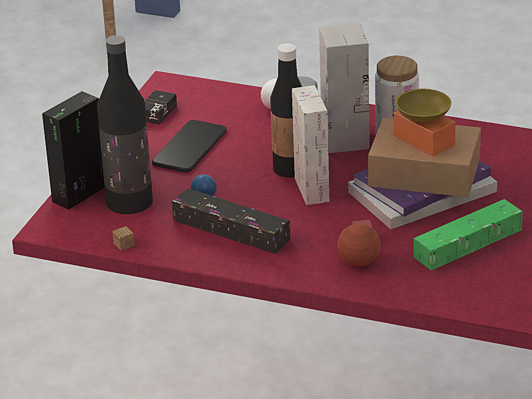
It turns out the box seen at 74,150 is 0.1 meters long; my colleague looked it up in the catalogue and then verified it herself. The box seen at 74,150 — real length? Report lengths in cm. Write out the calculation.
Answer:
Real span: about 10.0 cm, as given
So the length is 10.0 cm.
